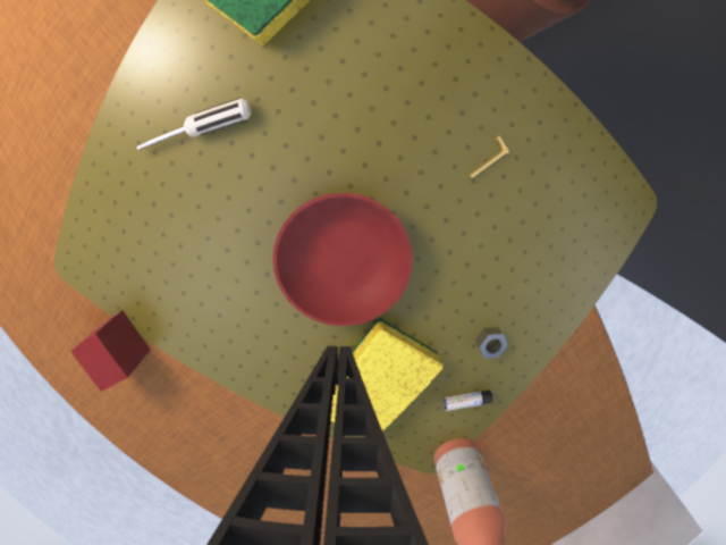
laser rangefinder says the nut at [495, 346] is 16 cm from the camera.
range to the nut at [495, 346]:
16 cm
